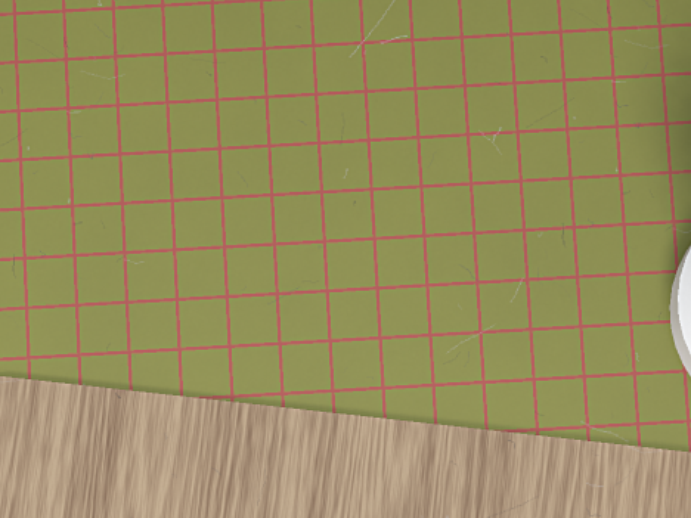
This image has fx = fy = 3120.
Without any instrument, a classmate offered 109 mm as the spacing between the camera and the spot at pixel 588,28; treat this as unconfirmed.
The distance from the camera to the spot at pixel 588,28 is 1084 mm.
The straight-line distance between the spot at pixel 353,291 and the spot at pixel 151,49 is 110 mm.
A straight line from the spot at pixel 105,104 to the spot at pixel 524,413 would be 180 mm long.
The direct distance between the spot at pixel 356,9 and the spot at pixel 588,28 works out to 81 mm.
